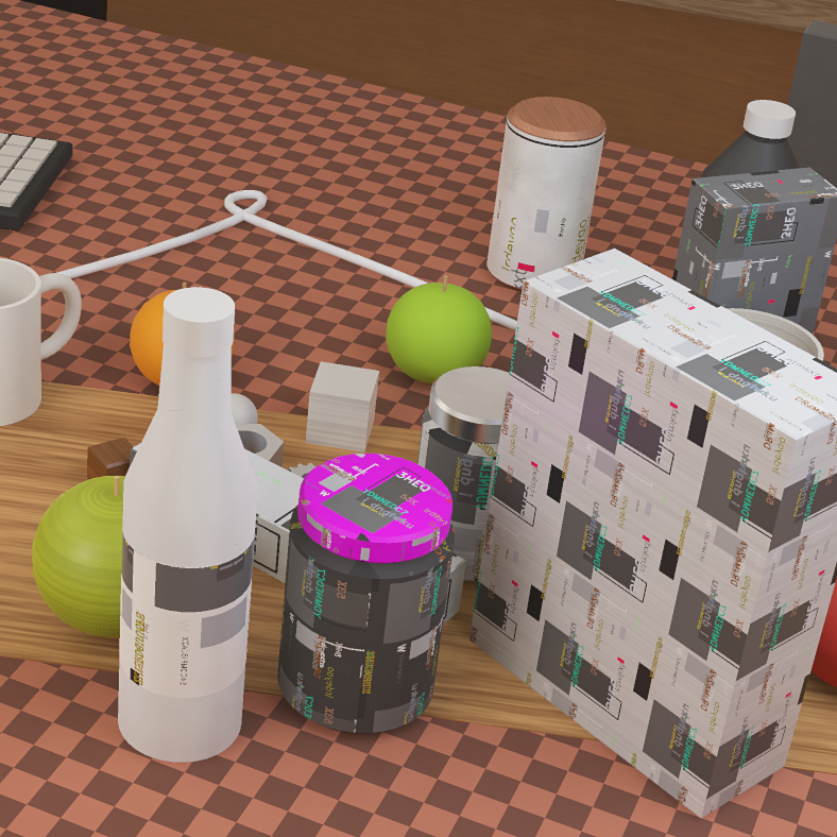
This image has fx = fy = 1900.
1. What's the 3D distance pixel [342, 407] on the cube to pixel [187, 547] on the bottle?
30.5 centimeters
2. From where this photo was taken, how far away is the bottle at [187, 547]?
83.2 centimeters
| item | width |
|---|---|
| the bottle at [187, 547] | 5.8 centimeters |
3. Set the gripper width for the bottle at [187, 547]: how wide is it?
5.8 centimeters
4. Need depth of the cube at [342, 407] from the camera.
111.5 centimeters
